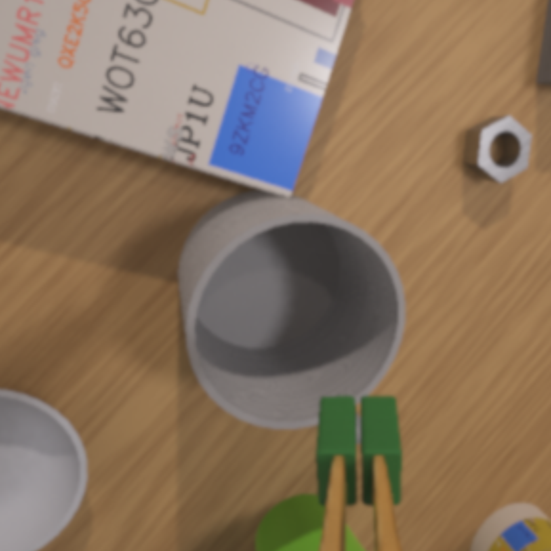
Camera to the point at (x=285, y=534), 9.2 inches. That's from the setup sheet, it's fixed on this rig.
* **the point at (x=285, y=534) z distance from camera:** 9.2 inches
